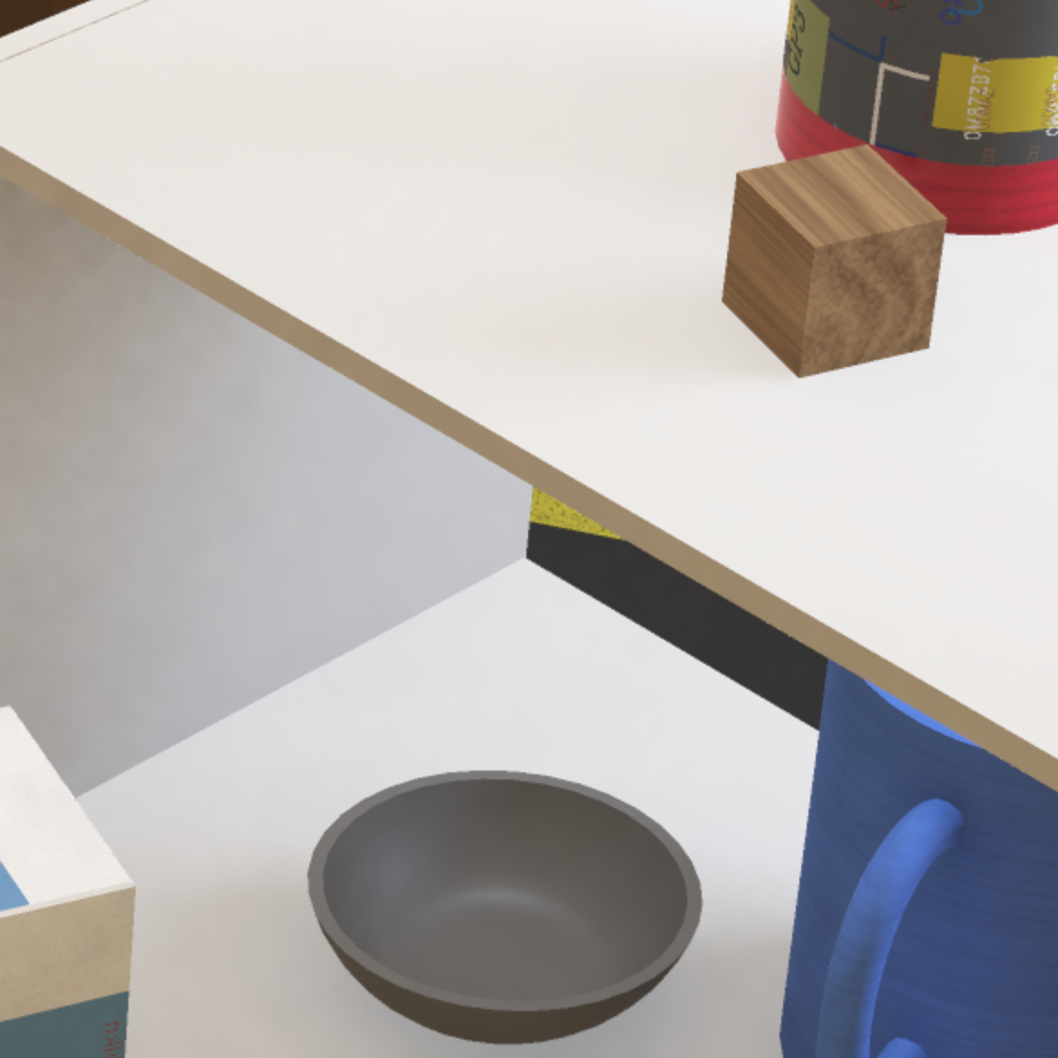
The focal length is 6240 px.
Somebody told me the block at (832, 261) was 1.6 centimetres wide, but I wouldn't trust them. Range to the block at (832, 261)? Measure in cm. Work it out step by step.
True size ≈ 4.2 cm
Edges: (724, 284), (943, 238)
Size in pixels = √((943 − 724)² + (284 − 238)²) = 224 px
Depth = focal length × true size ÷ size in pixels = 6240 × 4.2 ÷ 224 = 117.0 cm
